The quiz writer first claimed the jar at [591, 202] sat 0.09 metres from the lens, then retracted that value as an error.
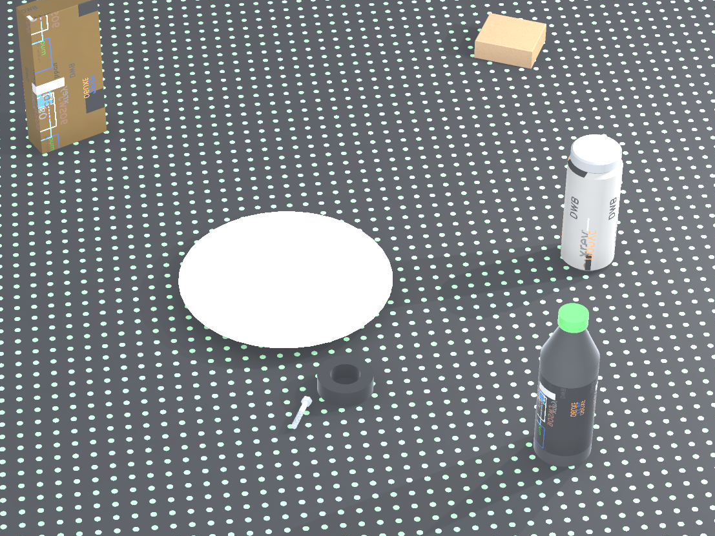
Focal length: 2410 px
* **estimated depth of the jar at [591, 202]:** 2.63 metres
